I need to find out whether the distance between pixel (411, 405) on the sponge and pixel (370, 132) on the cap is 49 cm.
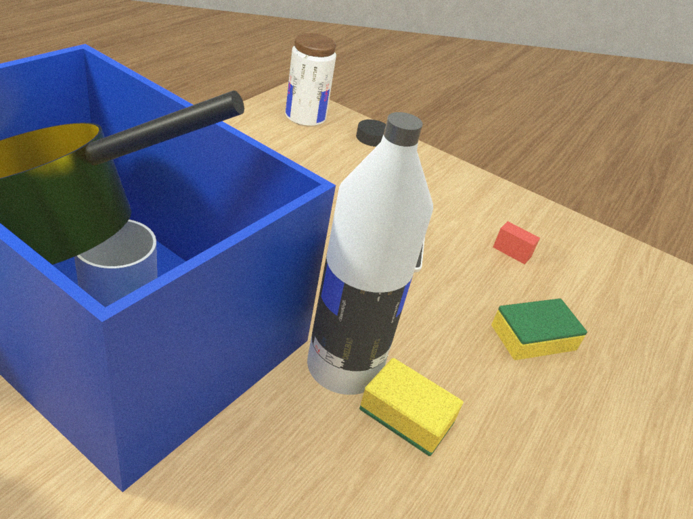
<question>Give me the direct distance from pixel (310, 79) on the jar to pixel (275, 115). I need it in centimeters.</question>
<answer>About 11.2 cm.</answer>
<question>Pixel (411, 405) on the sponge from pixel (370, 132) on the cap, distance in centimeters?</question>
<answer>About 60 cm.</answer>
